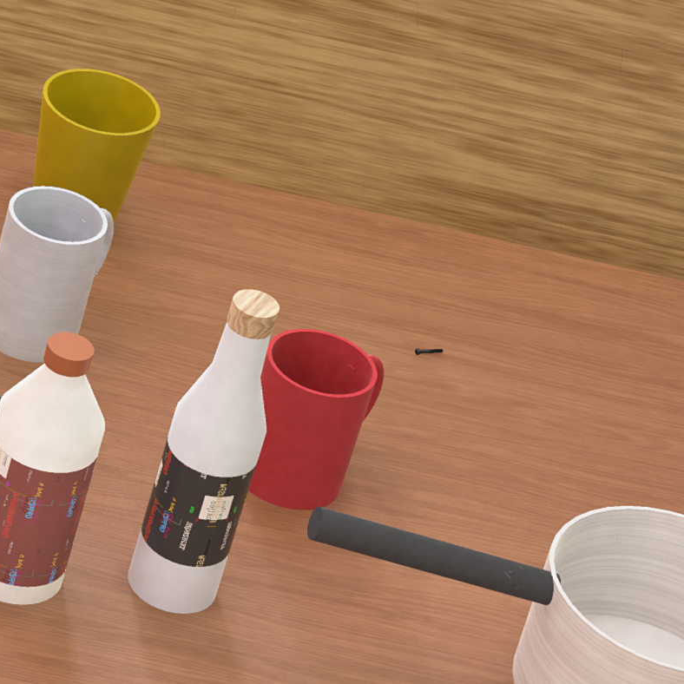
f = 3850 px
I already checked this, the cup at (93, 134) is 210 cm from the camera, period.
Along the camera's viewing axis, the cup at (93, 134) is 210 cm out.
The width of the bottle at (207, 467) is 4 cm.
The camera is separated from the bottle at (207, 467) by 185 cm.
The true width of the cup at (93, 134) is 6 cm.
